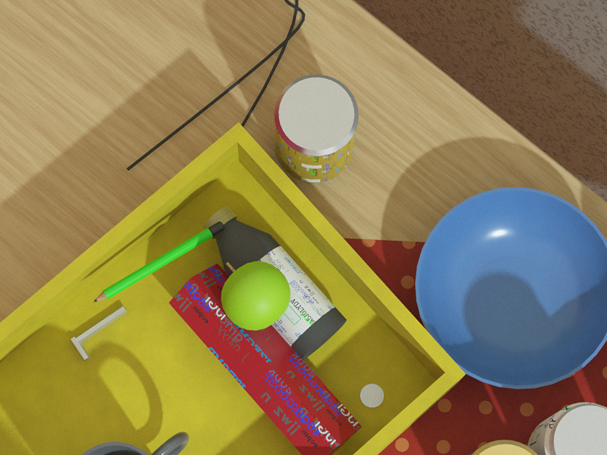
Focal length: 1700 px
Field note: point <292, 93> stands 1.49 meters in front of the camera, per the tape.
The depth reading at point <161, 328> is 1.55 meters.
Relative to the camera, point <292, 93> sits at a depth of 1.49 meters.
